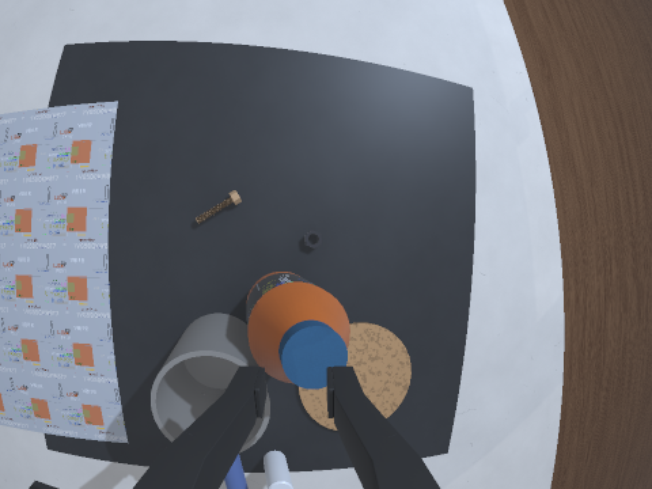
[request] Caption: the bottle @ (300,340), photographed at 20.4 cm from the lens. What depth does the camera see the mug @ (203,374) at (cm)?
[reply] about 35.8 cm
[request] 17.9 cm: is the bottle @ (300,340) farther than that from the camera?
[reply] yep
